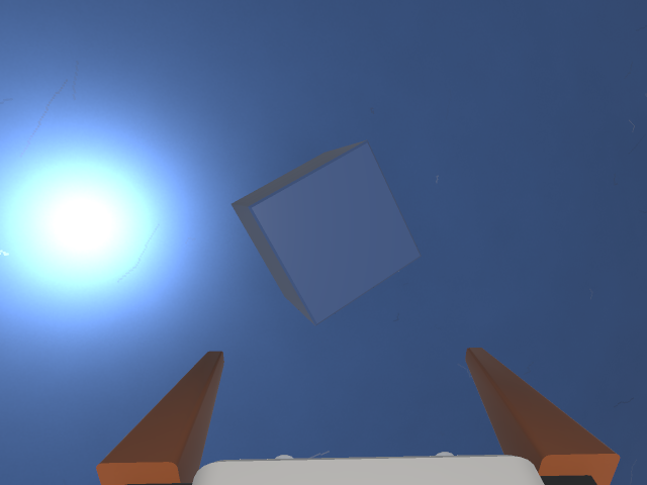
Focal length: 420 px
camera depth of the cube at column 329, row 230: 117 mm
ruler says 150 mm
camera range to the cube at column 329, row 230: 150 mm
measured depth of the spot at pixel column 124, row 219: 173 mm
